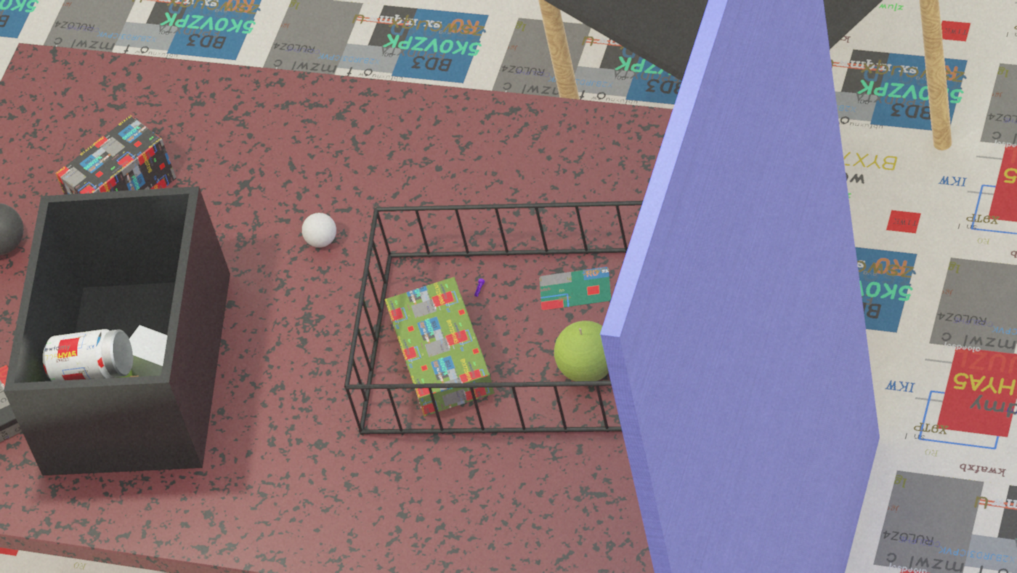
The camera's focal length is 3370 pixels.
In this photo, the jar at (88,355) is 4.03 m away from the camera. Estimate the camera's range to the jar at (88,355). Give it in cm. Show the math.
Distance ≈ 403.0 cm, as given
There's nothing to calculate: the depth is 403.0 cm.
